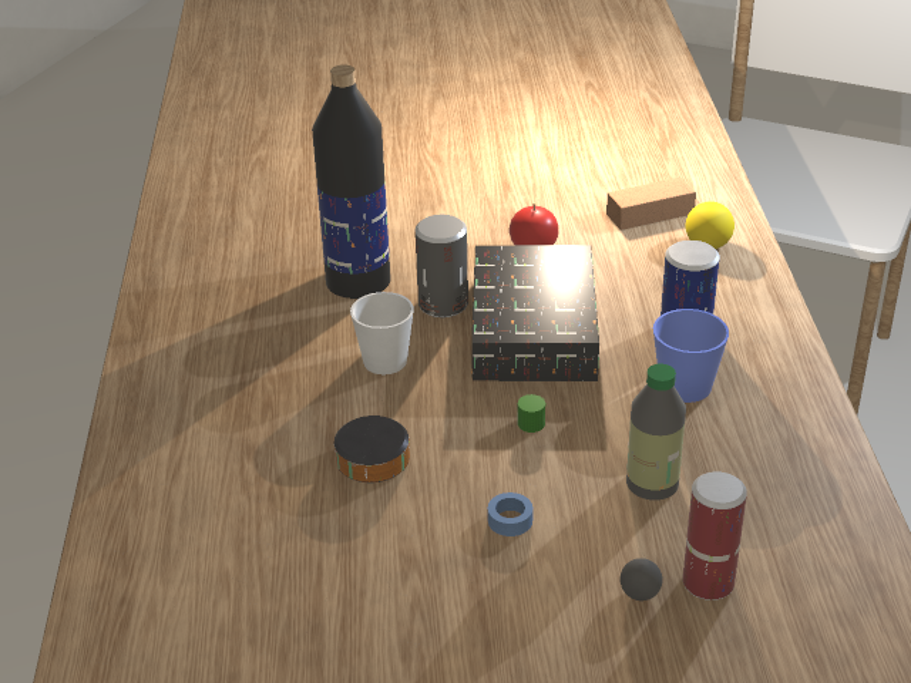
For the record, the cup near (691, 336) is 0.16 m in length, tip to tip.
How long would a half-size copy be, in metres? 0.08
